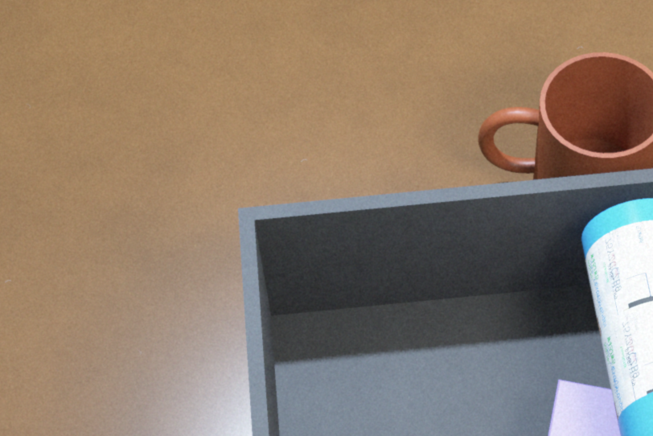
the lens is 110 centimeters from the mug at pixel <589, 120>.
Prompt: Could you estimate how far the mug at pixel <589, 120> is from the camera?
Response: 110 centimeters

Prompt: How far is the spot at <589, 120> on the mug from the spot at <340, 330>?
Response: Roughly 20.8 centimeters

